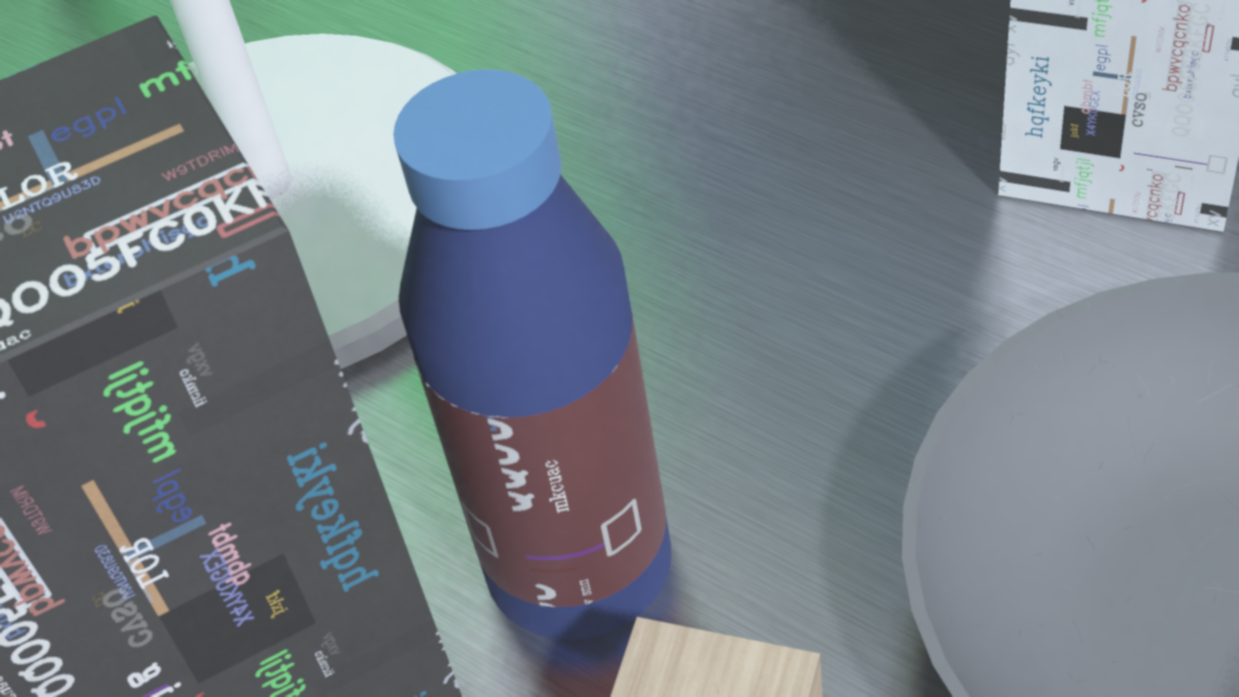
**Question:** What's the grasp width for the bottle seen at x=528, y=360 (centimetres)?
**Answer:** 4.5 centimetres

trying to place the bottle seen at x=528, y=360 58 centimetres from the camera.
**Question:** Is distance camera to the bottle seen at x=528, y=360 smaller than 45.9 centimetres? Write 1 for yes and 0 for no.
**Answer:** 1

